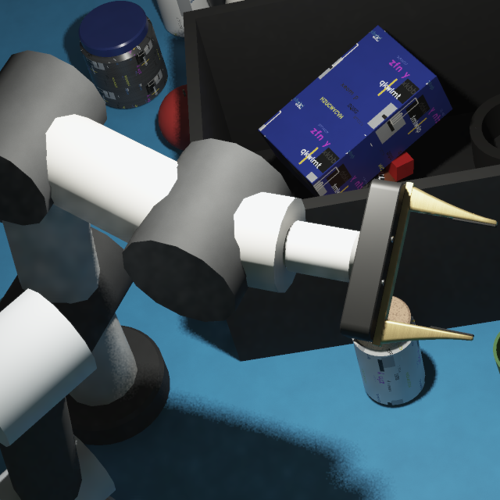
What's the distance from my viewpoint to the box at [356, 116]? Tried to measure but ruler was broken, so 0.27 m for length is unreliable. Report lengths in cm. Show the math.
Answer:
Real size ≈ 17.0 cm
Edges: (292, 173), (420, 62)
Size in pixels = √((420 − 292)² + (173 − 62)²) = 169 px
Focal length ≈ 1630 px
Depth = focal length × real size ÷ size in pixels = 1630 × 17.0 ÷ 169 = 164.0 cm
